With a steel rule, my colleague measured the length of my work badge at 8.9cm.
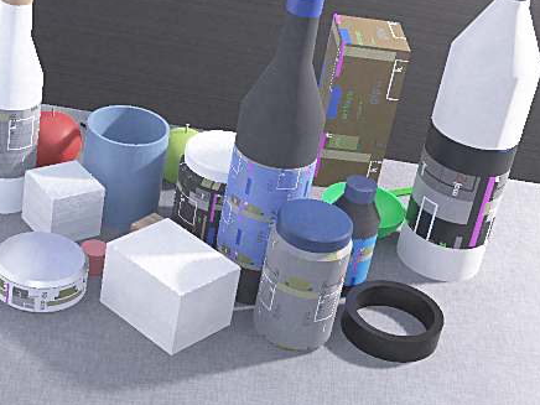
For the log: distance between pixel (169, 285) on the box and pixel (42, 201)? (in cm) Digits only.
18.9
